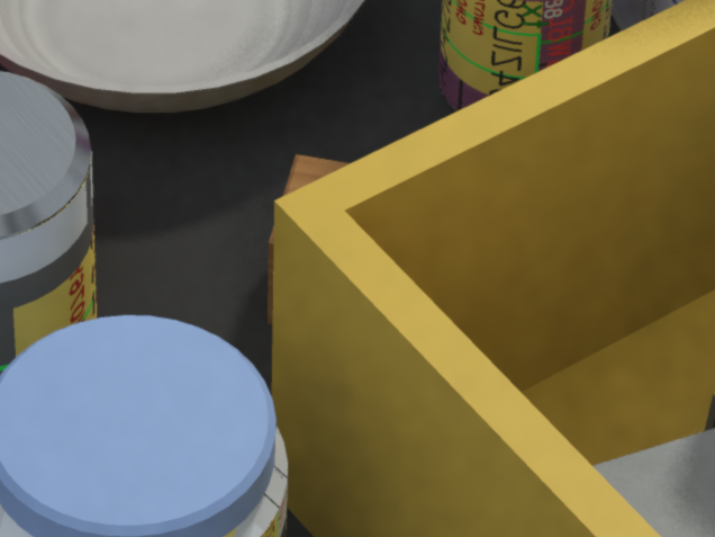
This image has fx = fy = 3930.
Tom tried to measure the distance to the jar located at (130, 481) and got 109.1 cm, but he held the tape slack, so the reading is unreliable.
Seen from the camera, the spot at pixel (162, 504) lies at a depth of 100.3 cm.
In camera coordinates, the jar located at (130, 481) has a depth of 100.8 cm.
